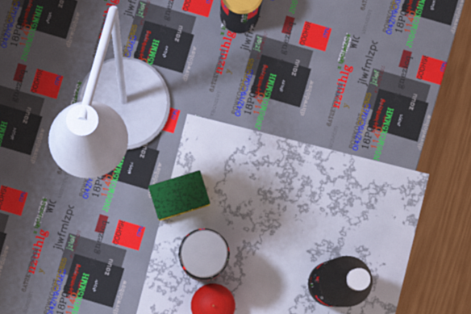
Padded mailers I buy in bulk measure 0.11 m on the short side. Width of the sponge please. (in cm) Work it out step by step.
Depth ≈ 164.6 cm
Edge pixels: (174, 177), (184, 212)
Size in the image = √((184 − 174)² + (212 − 177)²) = 36 px
Focal length ≈ 1000 px
Real size = depth × size in the image ÷ focal length = 164.6 × 36 ÷ 1000 = 5.9 cm
